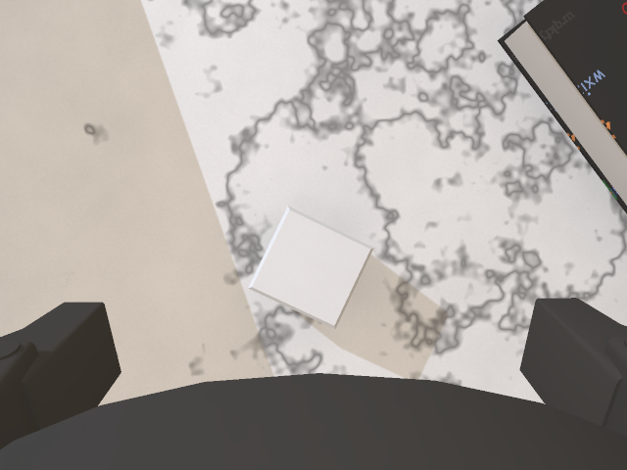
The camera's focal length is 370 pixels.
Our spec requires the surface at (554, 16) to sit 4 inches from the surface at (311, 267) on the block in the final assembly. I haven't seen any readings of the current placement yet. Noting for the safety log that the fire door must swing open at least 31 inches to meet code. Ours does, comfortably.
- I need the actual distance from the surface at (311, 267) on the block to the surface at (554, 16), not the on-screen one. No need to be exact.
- 5 inches.
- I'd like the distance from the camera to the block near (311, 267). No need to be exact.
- 5 inches.
